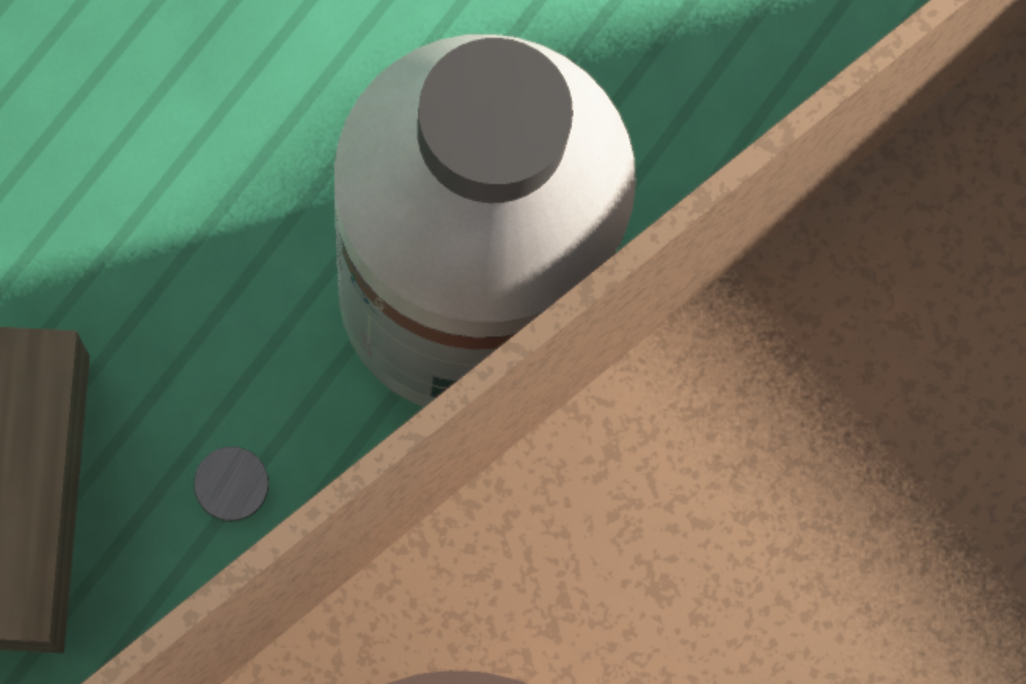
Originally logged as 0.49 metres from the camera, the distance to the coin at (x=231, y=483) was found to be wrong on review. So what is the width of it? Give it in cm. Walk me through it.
Distance ≈ 56.4 cm
Opposite edges: (194, 484), (267, 484)
Size in pixels = 267 − 194 = 73 px
Focal length ≈ 2290 px
Real size = distance × size in pixels ÷ focal length = 56.4 × 73 ÷ 2290 = 1.8 cm
